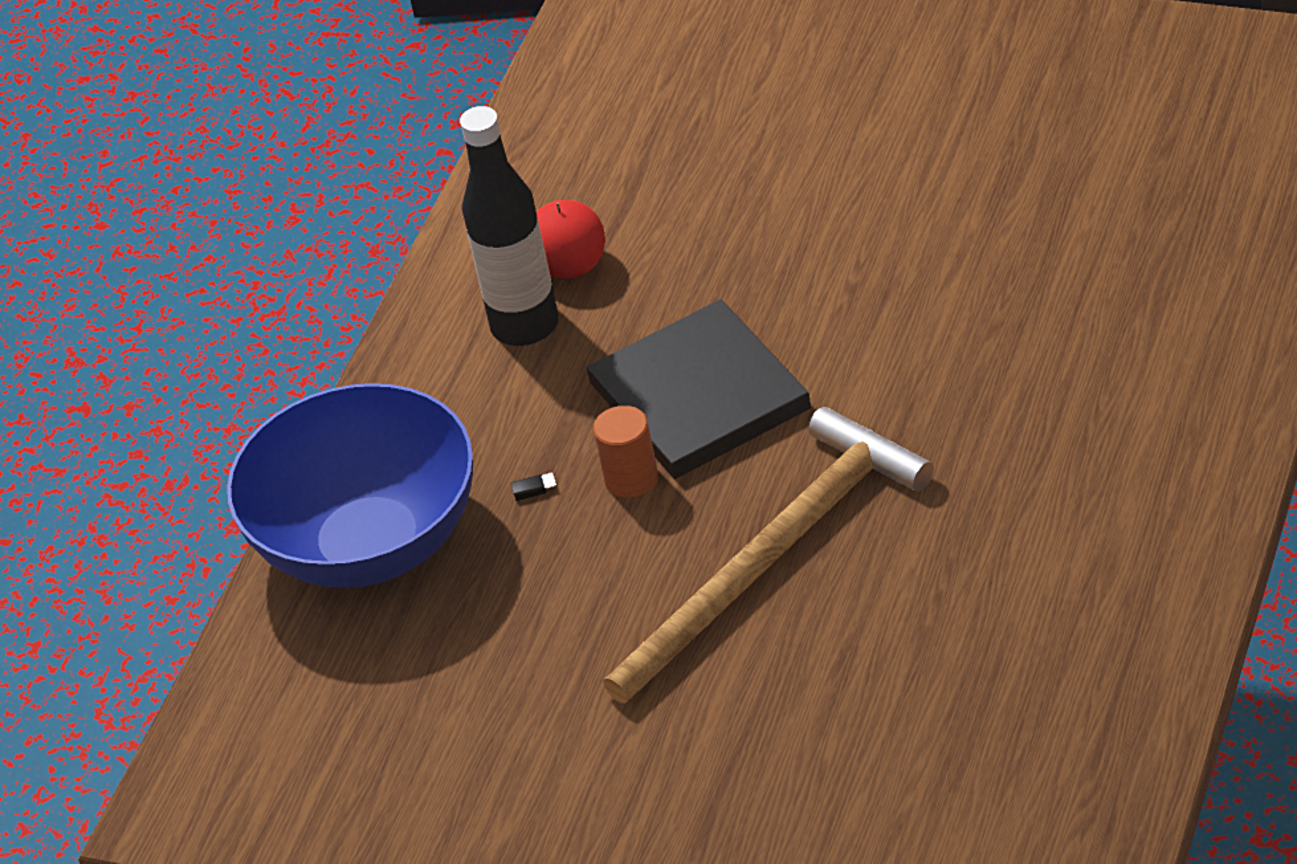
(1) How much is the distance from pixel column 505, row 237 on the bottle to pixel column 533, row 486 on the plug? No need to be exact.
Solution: 21 cm or so.
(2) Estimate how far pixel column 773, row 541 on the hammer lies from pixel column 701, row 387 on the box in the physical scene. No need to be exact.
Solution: That's roughly 19 cm.
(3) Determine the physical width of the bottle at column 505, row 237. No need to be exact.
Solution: Close to 6 cm.
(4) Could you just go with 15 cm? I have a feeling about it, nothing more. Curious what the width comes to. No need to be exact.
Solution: Looks like 6 cm.
